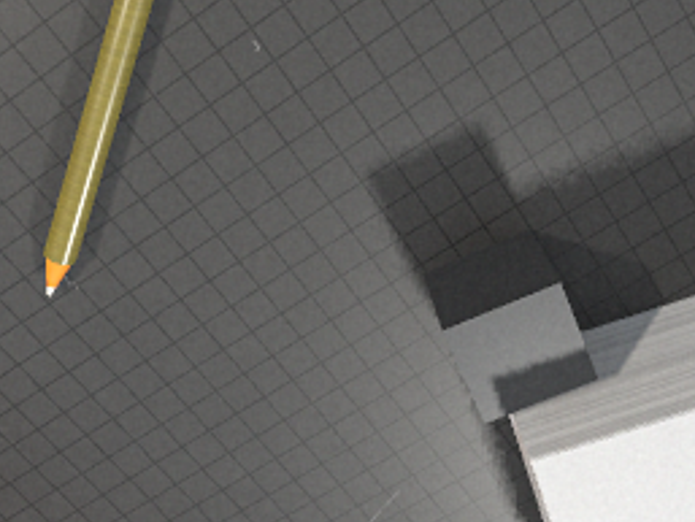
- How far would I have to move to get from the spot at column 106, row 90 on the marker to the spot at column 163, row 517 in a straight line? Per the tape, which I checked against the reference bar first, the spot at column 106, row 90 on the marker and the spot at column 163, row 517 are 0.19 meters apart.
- 0.19 meters
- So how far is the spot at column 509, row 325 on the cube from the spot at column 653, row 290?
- approx. 0.079 meters
